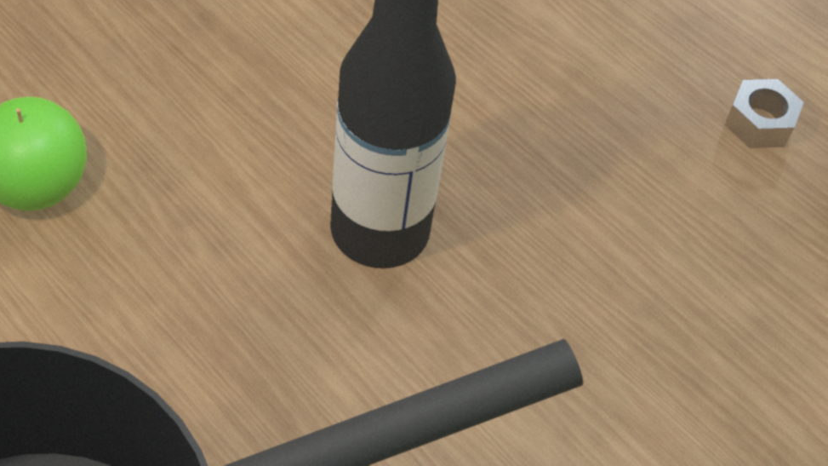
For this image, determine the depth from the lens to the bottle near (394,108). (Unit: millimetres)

~662 mm

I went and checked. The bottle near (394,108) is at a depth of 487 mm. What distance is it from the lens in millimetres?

487 mm

